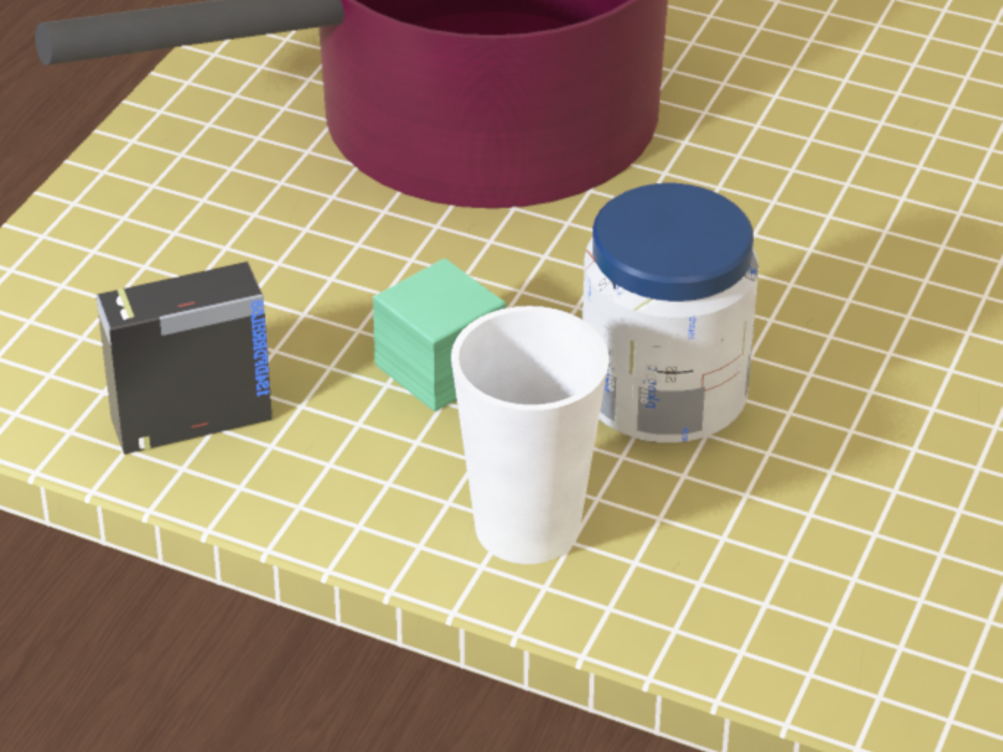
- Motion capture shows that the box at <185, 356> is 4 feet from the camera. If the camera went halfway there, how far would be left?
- 2 feet
